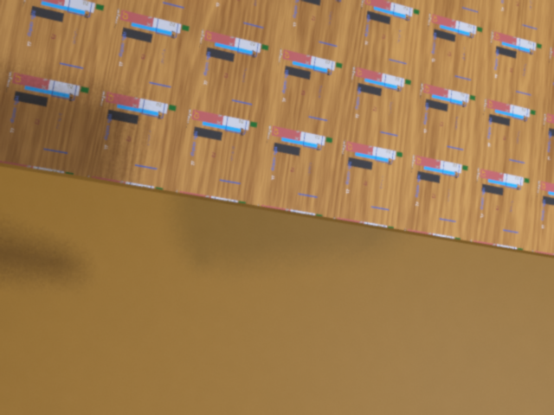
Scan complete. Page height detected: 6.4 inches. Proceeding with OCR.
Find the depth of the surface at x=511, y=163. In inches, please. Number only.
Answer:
48.3
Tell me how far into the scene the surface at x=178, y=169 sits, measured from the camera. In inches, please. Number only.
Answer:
40.7
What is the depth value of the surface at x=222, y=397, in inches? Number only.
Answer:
10.5
